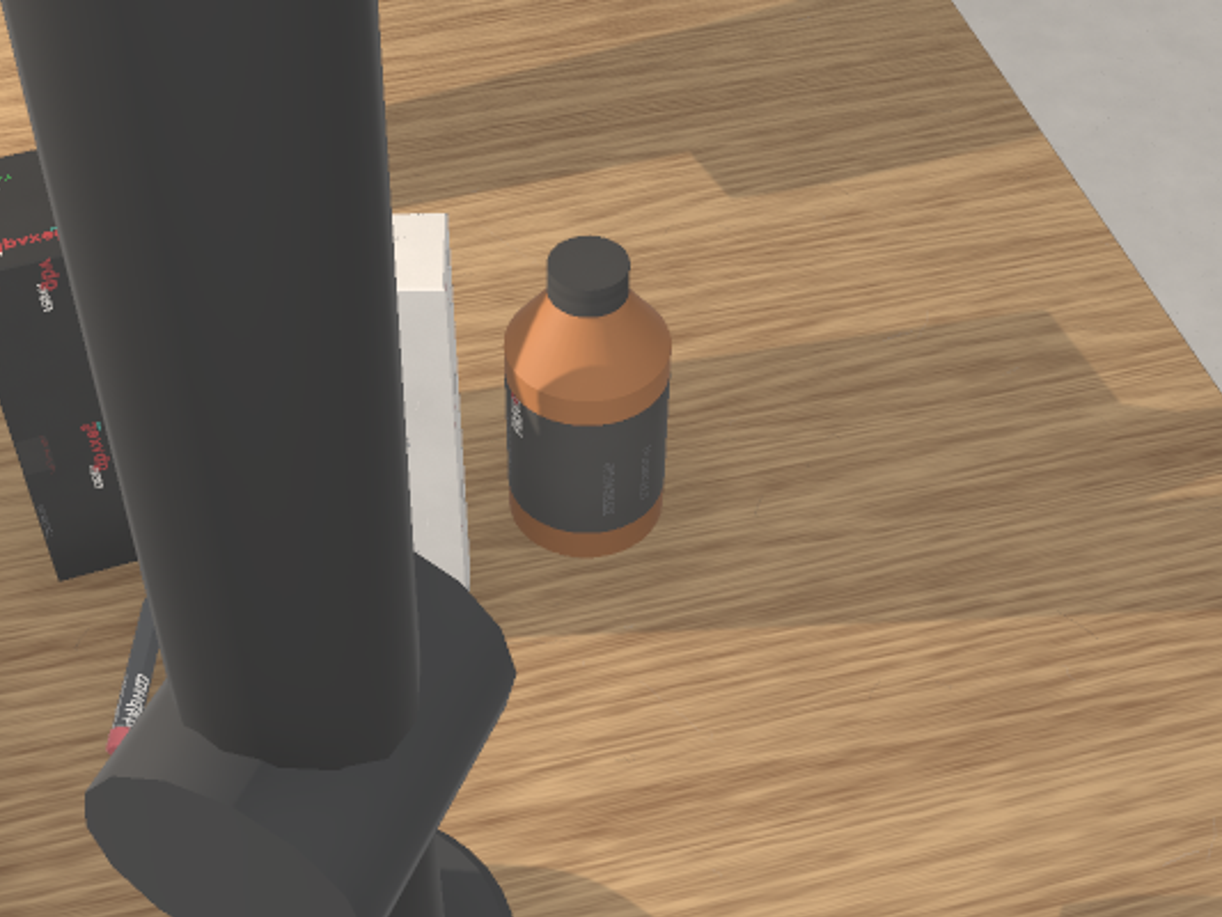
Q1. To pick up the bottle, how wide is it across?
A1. I'd say 0.061m.

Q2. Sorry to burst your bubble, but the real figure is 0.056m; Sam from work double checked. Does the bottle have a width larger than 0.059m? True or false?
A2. false

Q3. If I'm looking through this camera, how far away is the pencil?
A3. It's 0.637m away.

